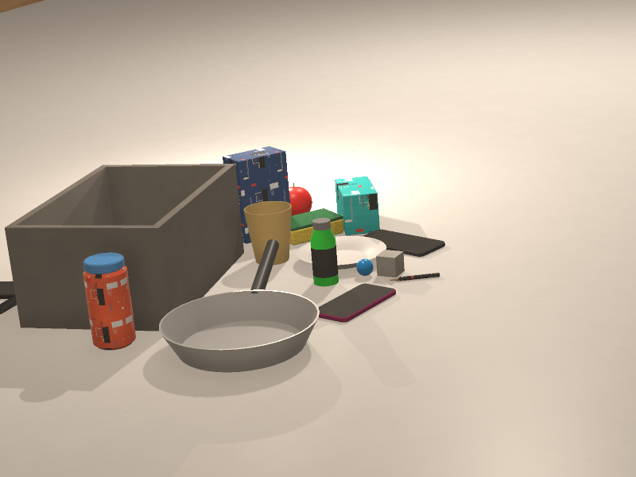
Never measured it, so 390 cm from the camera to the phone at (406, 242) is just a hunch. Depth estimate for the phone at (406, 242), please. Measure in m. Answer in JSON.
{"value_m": 2.26}

